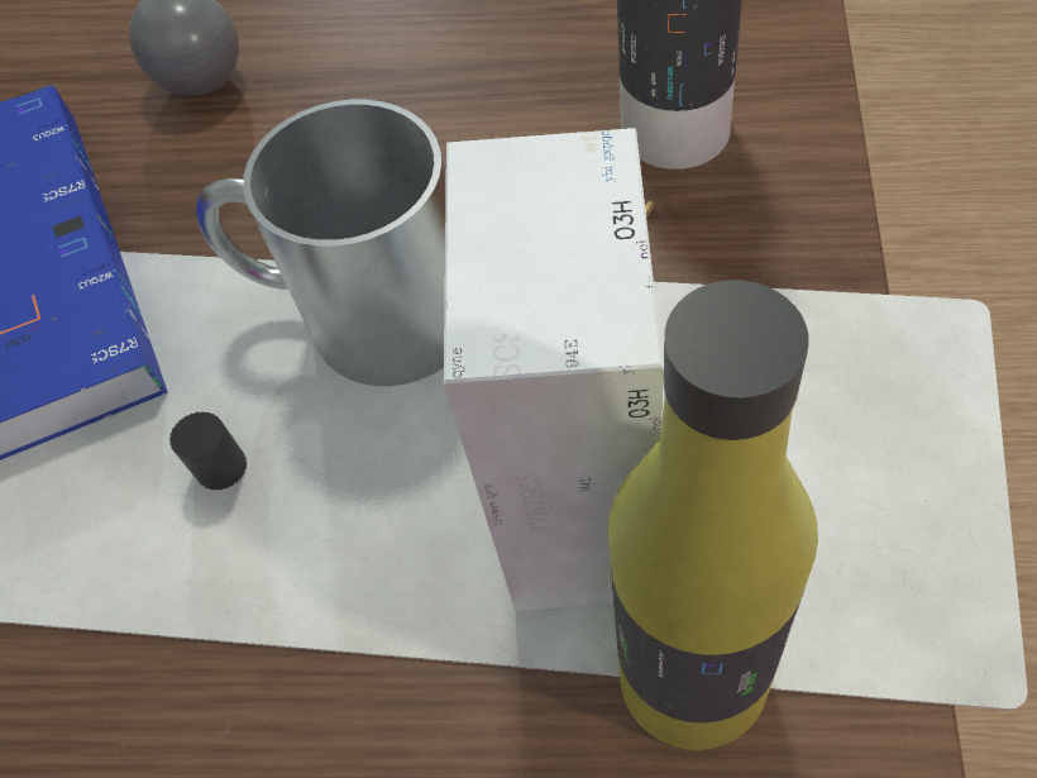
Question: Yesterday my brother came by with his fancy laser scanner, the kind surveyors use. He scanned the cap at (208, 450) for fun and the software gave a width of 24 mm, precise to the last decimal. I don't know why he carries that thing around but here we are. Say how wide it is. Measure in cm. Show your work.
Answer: True size ≈ 2.4 cm (from the question)
No estimate is needed, so the answer is 2.4 cm.
